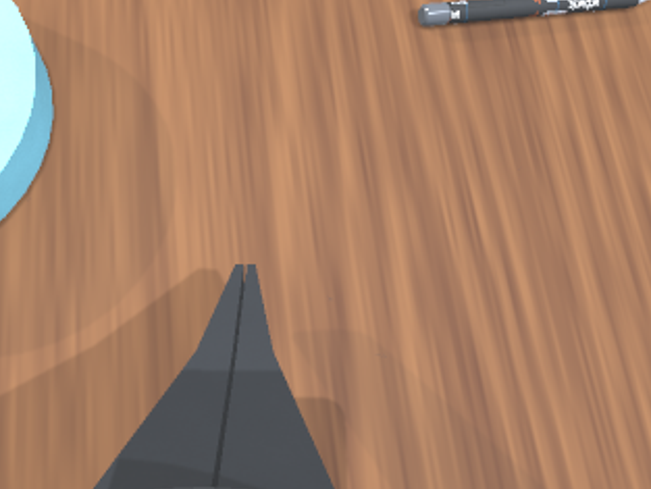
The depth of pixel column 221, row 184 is 8 inches.
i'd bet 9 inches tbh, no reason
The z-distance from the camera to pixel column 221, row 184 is 8 inches.
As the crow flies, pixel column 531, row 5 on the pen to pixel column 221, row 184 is 6 inches.
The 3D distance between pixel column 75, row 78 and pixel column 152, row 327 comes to 4 inches.
